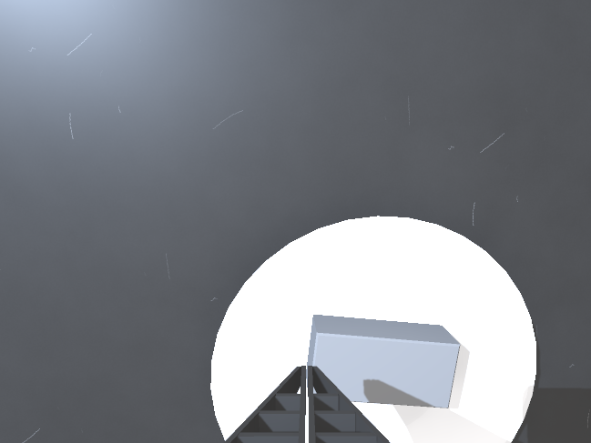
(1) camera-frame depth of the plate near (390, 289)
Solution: about 21.6 cm
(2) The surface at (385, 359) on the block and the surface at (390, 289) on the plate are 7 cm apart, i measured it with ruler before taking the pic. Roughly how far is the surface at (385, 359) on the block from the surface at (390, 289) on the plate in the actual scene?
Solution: 7 cm
